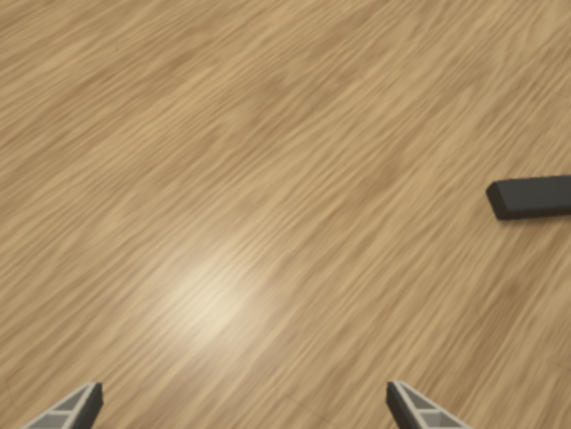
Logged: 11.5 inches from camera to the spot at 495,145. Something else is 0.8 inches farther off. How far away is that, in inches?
12.3 inches
